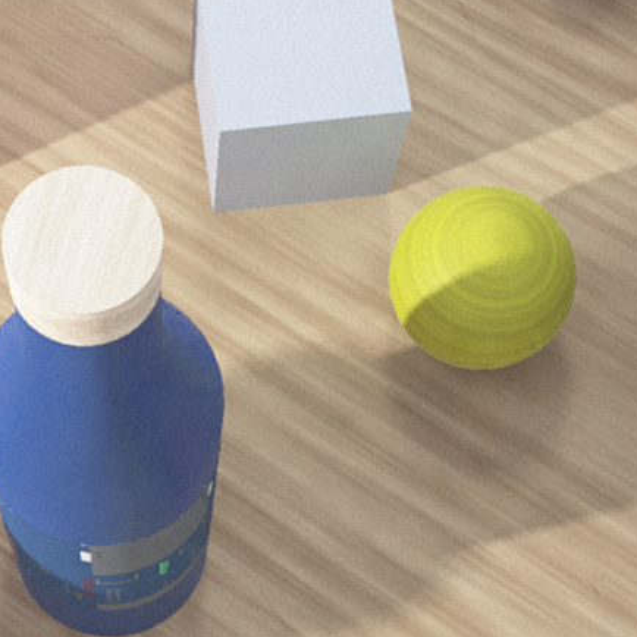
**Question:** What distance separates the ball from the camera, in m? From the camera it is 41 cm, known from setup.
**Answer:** 0.41 m.

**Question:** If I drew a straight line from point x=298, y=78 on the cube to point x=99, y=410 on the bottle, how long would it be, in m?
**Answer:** About 0.156 m.

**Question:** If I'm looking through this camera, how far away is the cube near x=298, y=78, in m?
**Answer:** About 0.424 m.

